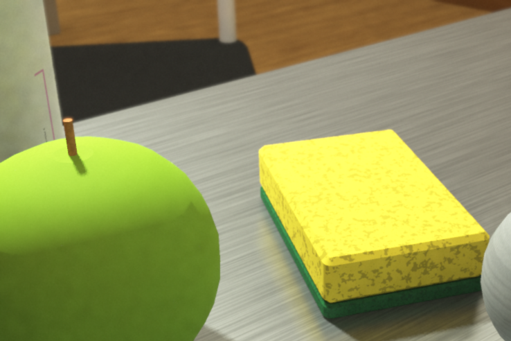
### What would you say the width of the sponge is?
0.069 meters

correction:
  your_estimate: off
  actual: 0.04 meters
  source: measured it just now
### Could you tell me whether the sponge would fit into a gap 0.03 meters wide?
No

